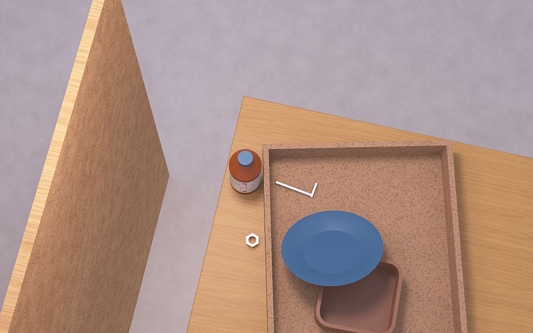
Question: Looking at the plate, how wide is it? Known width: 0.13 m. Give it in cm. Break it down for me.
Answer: Physical size = 13.0 cm (given)
Answer: 13.0 cm
